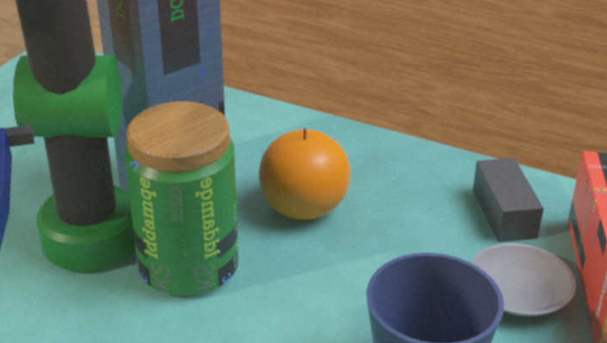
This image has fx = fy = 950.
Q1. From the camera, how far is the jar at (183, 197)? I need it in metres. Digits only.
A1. 0.65

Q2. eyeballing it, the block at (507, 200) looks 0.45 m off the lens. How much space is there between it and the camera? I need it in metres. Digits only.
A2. 0.75

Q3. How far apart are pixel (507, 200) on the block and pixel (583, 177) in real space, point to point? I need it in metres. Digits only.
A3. 0.06

